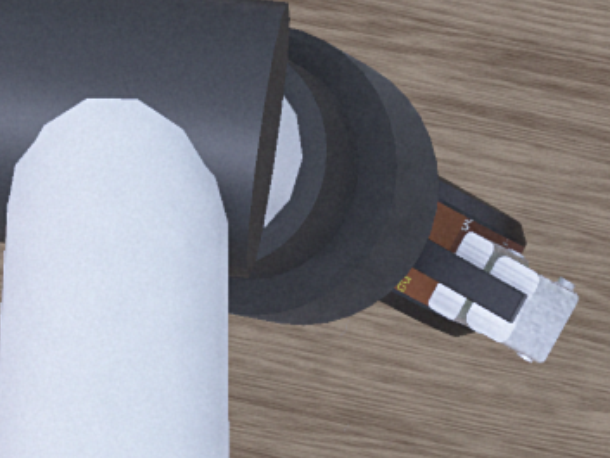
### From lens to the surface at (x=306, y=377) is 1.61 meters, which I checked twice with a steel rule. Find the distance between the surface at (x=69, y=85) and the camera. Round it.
That's 0.52 meters.

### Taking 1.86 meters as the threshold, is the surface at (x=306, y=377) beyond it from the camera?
no

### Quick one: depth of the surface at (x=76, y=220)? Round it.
Depth: 0.5 meters.

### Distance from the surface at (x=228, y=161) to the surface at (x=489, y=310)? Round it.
I get 0.15 meters.

